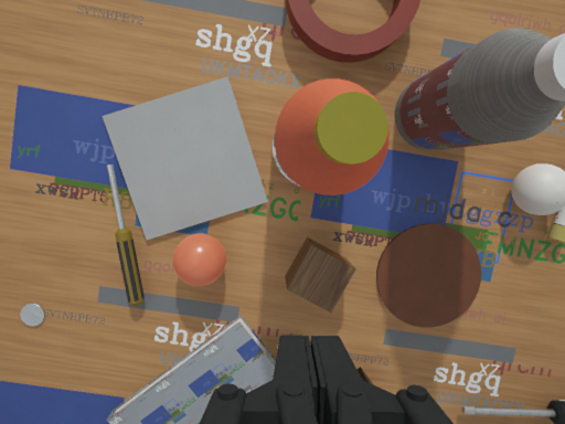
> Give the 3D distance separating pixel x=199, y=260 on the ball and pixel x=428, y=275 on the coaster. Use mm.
201 mm.
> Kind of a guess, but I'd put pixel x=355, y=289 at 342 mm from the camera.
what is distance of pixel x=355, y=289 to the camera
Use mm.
363 mm.
